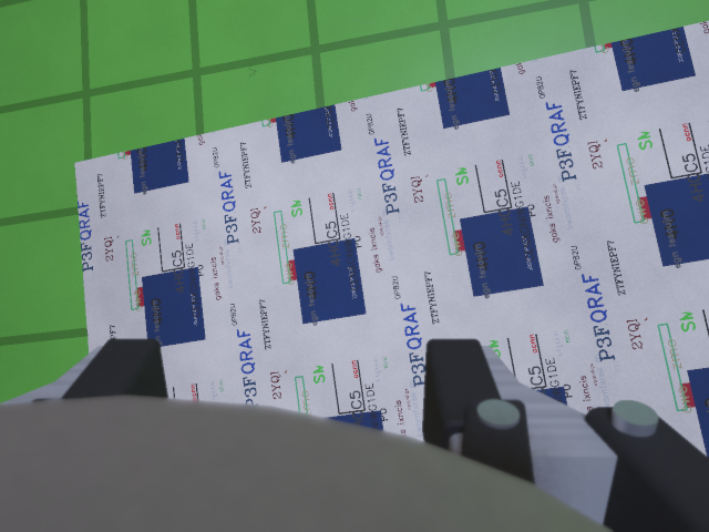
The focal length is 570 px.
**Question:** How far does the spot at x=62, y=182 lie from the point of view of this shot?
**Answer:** 0.272 metres.

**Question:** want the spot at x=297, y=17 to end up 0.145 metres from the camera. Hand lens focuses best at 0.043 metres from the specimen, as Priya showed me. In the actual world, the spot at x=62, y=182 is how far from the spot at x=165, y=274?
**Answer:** 0.072 metres.

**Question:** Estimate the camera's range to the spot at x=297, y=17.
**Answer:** 0.259 metres.

